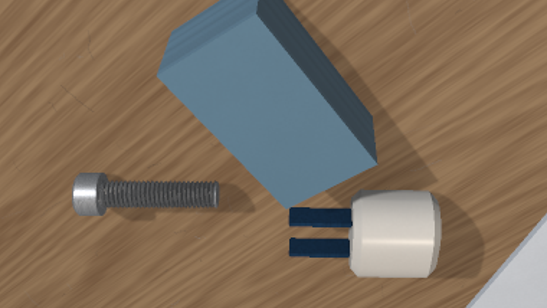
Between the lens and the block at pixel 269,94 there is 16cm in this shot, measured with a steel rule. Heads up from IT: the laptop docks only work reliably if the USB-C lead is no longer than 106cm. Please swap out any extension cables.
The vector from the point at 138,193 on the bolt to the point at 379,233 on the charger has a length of 7.1cm.
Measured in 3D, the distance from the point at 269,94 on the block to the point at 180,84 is 2.1cm.
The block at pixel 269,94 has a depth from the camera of 16cm.
